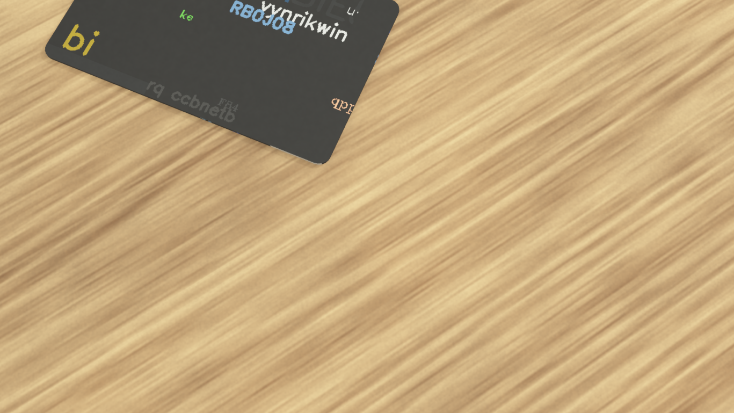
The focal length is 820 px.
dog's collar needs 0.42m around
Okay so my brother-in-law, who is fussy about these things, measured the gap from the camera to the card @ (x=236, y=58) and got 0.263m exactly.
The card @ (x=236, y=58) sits 0.263m from the camera.
